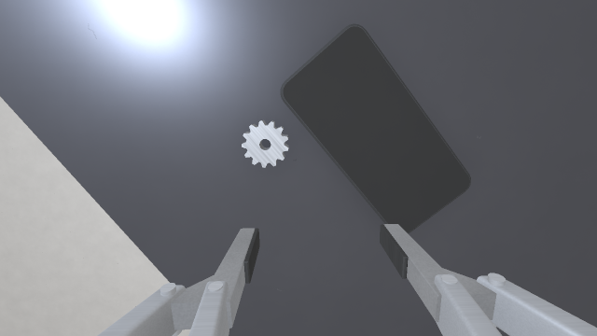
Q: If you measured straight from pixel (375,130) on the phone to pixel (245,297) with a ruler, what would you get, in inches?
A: That's roughly 6.8 inches.
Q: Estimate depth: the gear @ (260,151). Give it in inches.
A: Roughly 7.3 inches.
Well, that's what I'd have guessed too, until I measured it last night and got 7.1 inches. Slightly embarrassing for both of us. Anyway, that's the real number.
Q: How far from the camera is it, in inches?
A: I'll go with the given 7.1 inches.
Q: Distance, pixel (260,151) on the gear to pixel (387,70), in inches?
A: I get 4 inches.
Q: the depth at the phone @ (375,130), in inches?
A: The camera is 7.2 inches from the phone @ (375,130).
